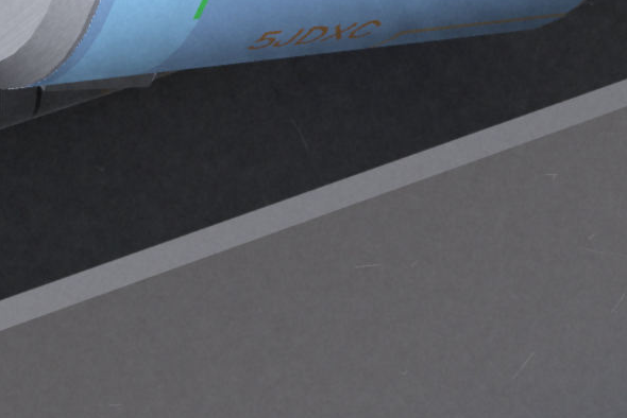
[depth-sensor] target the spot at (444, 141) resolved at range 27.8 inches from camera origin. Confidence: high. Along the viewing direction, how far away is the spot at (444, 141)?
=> 27.8 inches
